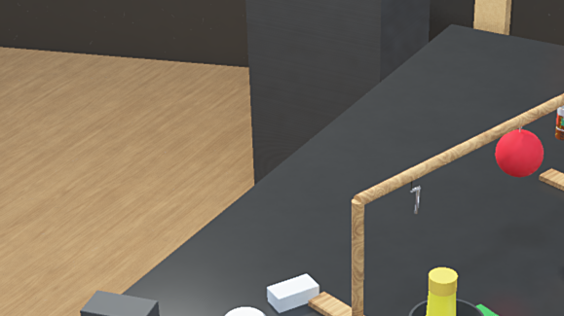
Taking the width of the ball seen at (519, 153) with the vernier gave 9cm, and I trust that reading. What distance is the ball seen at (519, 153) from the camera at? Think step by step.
Physical size = 9.0 cm (given)
Edge pixels: (496, 153), (543, 153)
Apparent size = 543 - 496 = 47 px
Focal length ~ 1220 px
Distance from the camera = focal length * physical size / apparent size = 1220 * 9.0 / 47 = 233.6 cm
